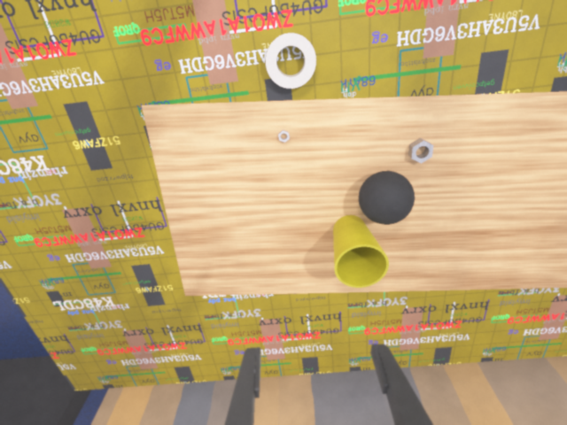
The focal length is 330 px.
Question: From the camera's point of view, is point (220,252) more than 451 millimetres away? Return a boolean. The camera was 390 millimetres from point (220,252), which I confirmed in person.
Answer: False.

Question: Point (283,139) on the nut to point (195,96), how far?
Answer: 91 millimetres.

